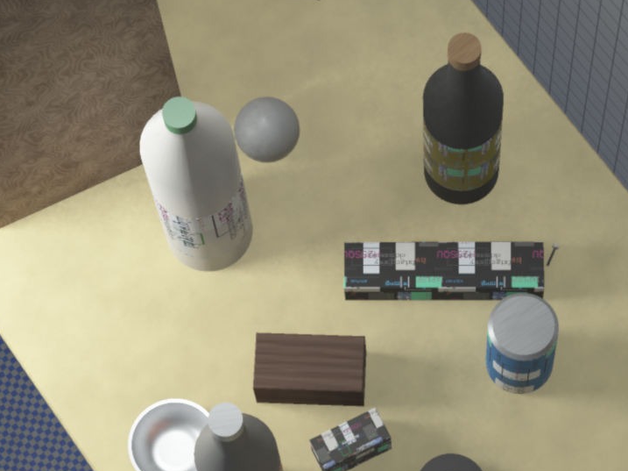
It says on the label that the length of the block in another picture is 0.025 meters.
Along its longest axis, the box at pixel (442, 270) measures 0.2 meters.
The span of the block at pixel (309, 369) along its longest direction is 0.1 meters.
